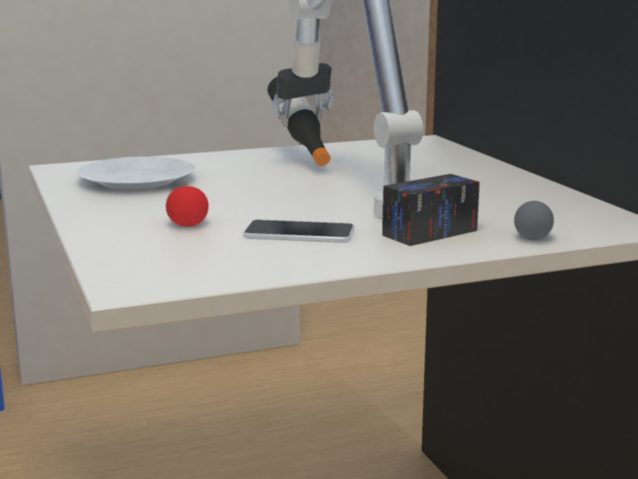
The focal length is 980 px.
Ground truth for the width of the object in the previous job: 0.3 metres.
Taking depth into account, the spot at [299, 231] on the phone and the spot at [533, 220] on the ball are 0.34 metres apart.
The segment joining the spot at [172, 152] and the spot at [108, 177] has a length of 0.97 metres.
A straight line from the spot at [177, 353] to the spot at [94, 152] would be 0.65 metres long.
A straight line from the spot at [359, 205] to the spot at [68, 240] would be 0.47 metres long.
